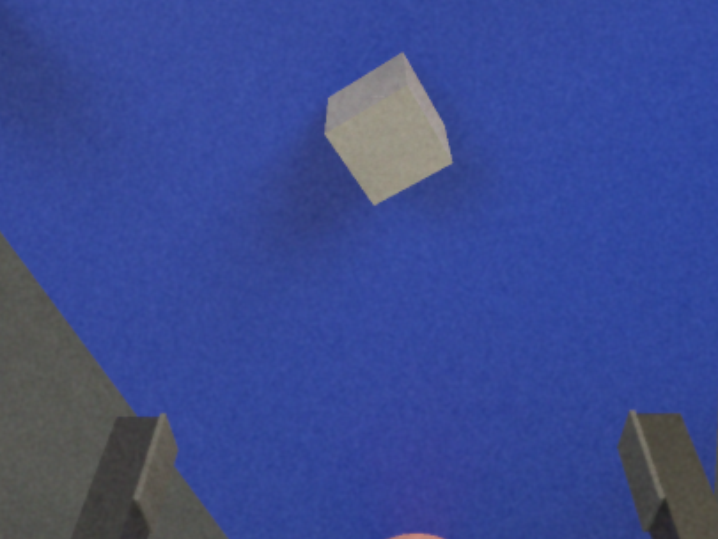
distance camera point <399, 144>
Around 222 millimeters

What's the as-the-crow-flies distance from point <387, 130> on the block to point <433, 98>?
Around 34 millimeters

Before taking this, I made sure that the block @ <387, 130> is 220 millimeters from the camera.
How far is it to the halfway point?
110 millimeters

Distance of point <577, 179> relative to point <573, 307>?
Around 63 millimeters

